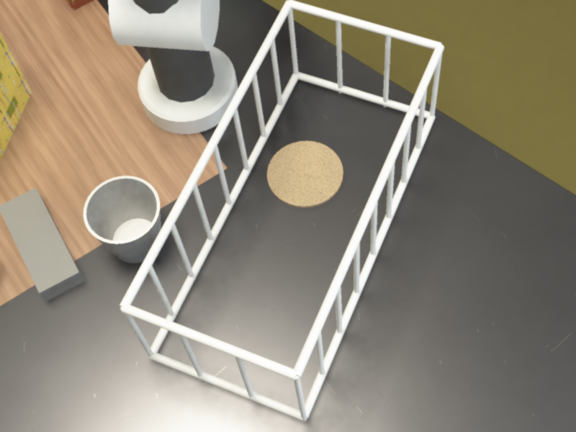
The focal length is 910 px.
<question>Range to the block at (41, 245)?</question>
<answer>approx. 104.3 centimeters</answer>
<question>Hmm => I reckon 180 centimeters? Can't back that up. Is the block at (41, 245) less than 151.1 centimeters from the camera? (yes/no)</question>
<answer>yes</answer>
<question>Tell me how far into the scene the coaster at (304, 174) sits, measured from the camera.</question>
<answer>approx. 108.8 centimeters</answer>
